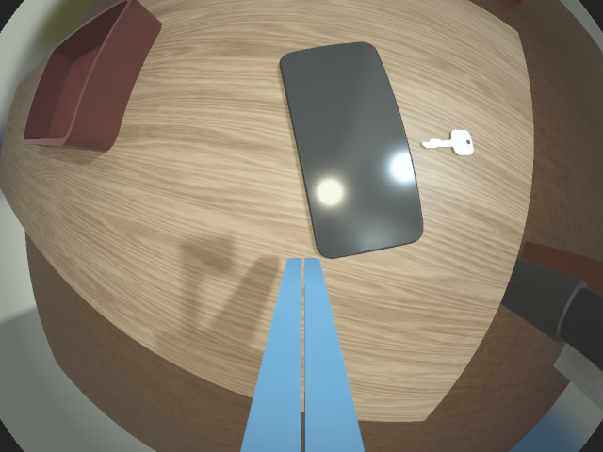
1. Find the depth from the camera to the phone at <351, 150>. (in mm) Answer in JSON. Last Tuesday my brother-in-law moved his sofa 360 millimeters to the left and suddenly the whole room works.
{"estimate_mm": 139}
